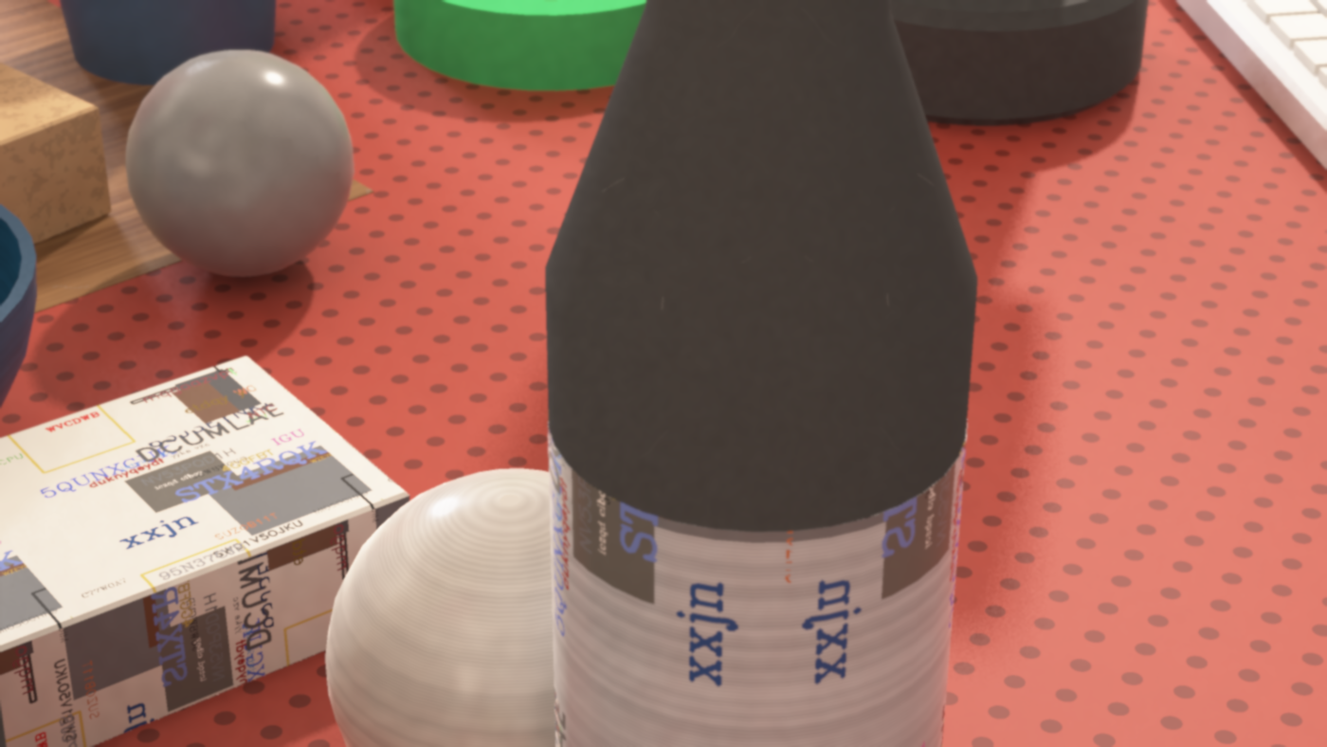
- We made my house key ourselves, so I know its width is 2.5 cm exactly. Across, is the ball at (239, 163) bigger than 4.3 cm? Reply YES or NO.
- YES
